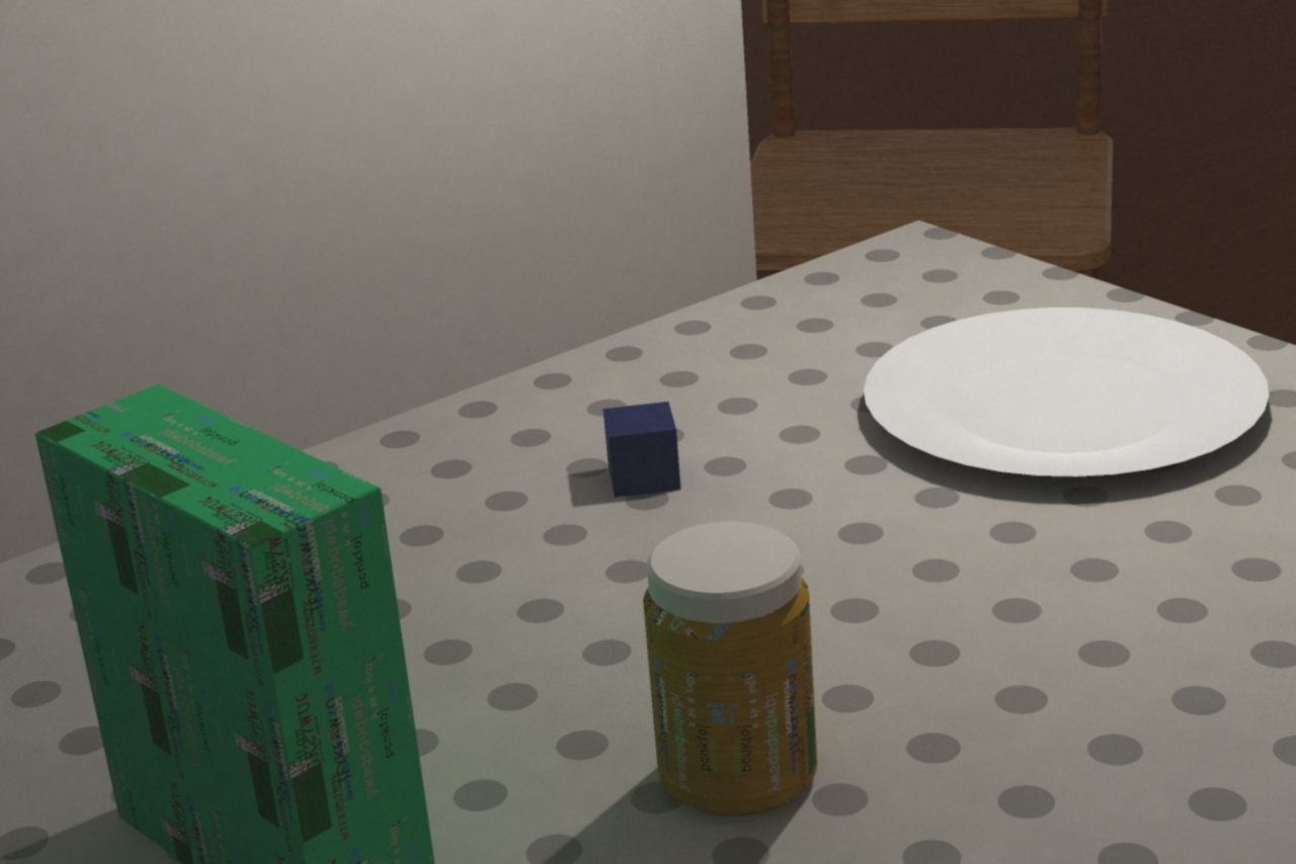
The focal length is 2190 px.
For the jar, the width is 7 cm.
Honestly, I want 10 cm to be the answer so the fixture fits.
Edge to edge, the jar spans 7 cm.
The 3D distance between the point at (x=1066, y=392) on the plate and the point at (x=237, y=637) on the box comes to 64 cm.
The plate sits 132 cm from the camera.
